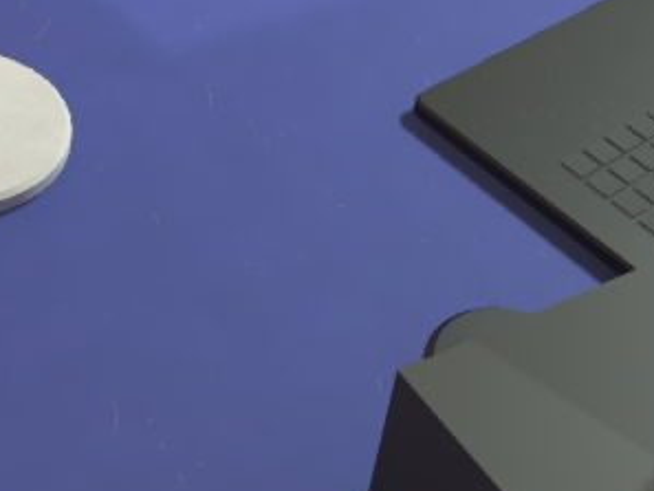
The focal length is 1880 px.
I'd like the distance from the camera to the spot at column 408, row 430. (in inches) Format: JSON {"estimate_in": 24.4}
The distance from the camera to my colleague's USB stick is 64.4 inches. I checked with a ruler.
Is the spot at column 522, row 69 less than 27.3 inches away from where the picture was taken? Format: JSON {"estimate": false}
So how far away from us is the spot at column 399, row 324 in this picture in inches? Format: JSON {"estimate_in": 37.7}
